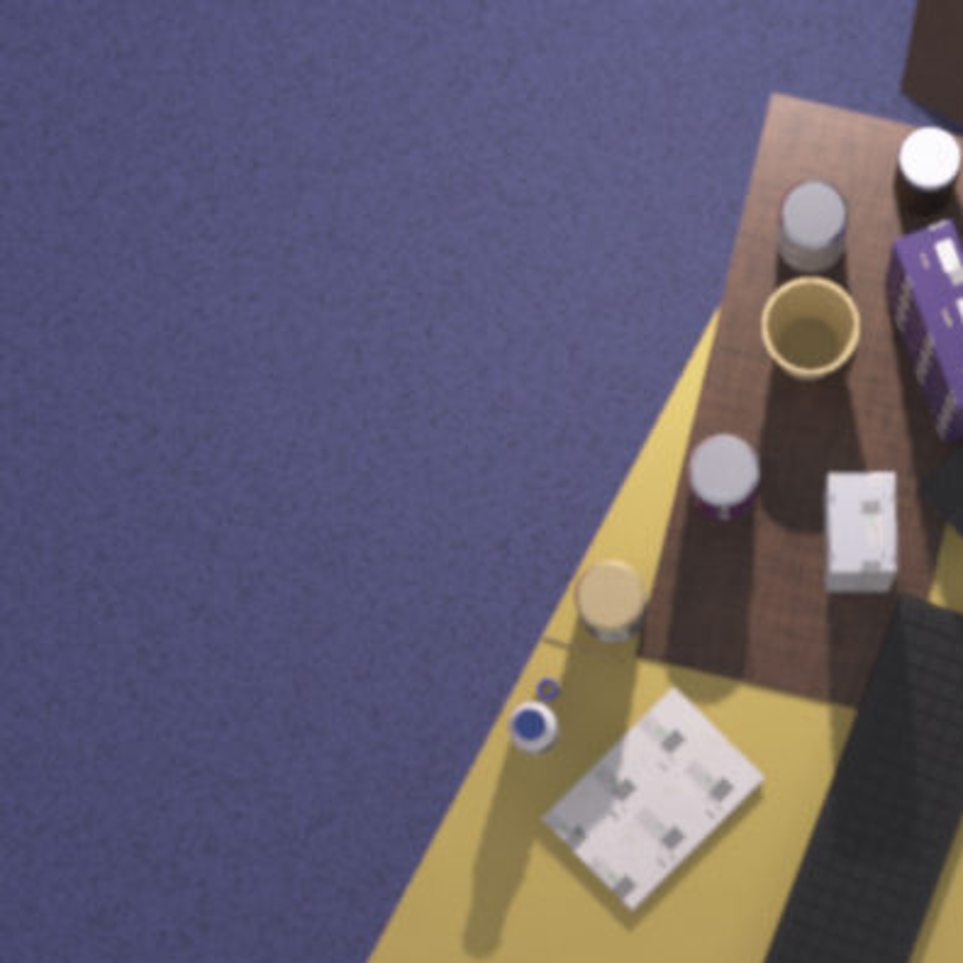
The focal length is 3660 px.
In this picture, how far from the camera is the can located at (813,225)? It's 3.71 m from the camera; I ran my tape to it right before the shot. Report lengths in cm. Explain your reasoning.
Depth ≈ 371.0 cm (your figure)
Answer: 371.0 cm
